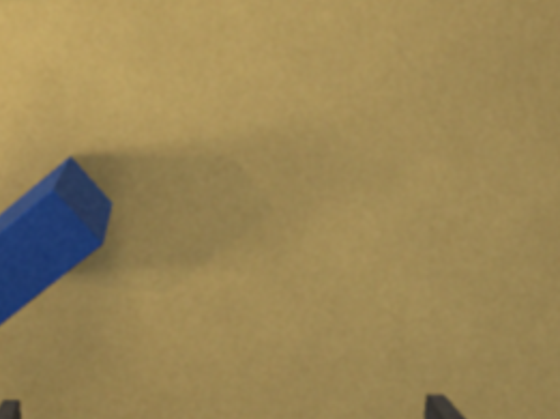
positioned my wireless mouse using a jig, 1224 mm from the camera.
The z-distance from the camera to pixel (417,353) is 485 mm.
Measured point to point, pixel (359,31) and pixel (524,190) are 144 mm apart.
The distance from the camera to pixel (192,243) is 436 mm.
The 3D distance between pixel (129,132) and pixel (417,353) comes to 240 mm.
